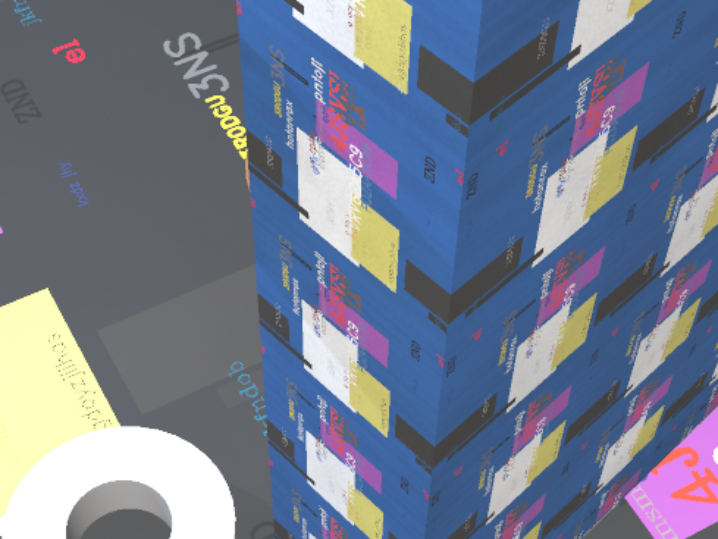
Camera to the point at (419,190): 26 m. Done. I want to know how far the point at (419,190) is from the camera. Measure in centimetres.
Roughly 26 centimeters. The 26 m figure must have the wrong number or unit.
